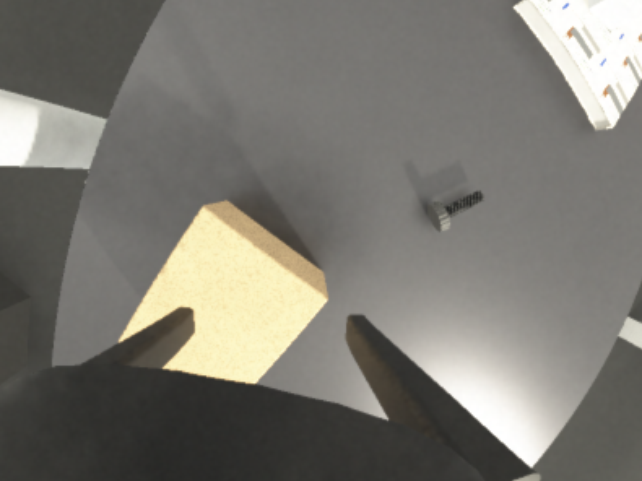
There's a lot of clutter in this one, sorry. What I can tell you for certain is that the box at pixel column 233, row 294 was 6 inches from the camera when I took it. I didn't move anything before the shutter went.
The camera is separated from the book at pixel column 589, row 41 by 6 inches.
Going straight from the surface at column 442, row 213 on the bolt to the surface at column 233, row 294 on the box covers 5 inches.
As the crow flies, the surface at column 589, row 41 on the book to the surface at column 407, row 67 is 6 inches.
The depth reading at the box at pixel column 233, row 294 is 6 inches.
